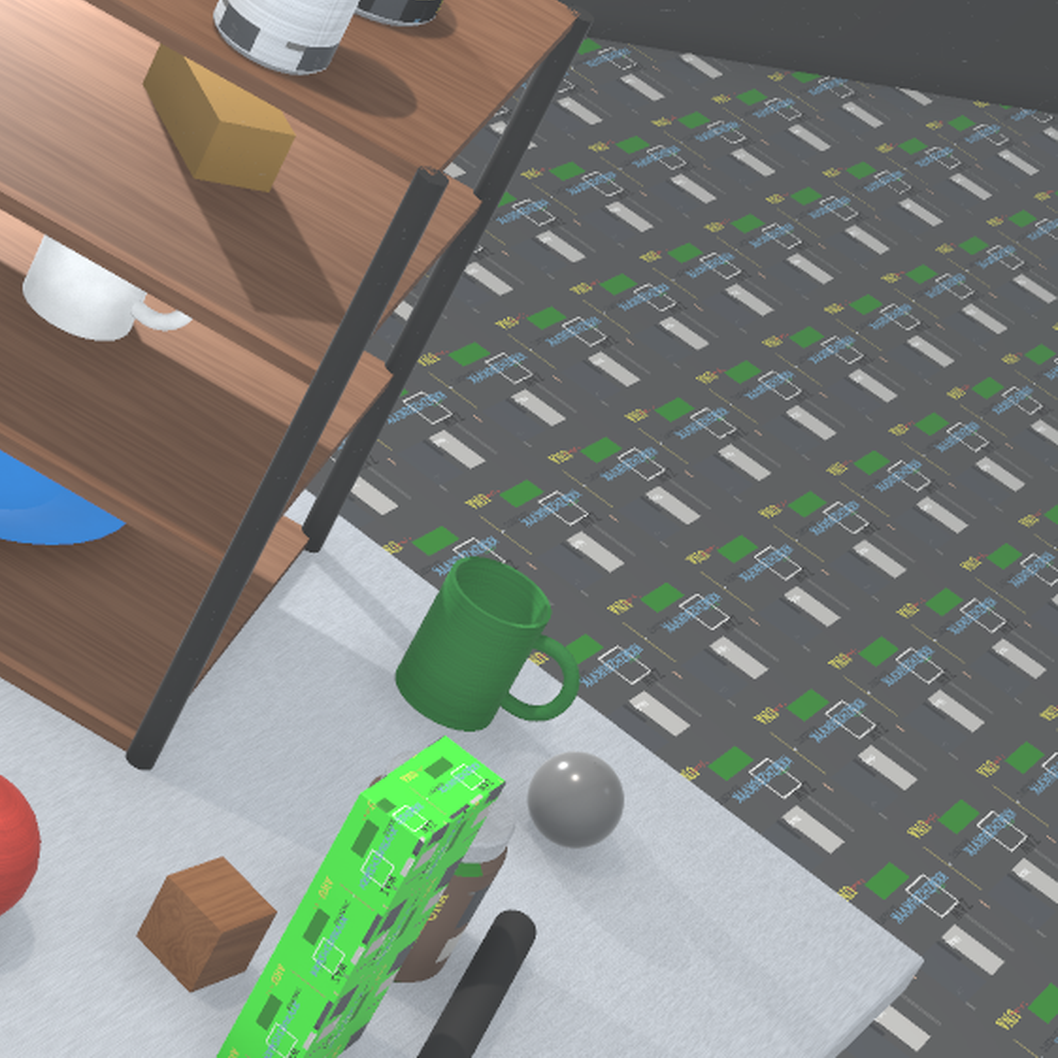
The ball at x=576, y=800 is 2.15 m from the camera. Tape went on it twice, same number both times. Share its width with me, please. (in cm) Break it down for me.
Depth ≈ 215.0 cm, as given
Edge pixels: (532, 821), (617, 779)
Size in pixels = √((617 - 532)² + (821 - 779)²) = 95 px
Focal length ≈ 3520 px
Real size = depth × size in pixels / focal length = 215.0 × 95 / 3520 = 5.8 cm
